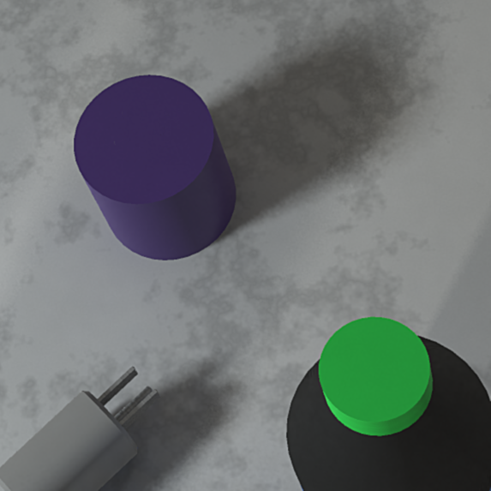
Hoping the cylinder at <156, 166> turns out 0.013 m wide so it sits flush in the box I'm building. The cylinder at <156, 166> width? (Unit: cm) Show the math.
Distance ~ 70.8 cm
Edges: (92, 193), (220, 142)
Span in pixels = sqrt((220 - 92)**2 + (193 - 142)**2) = 138 px
Focal length ~ 1880 px
Actual span = distance * span in pixels / focal length = 70.8 * 138 / 1880 = 5.2 cm
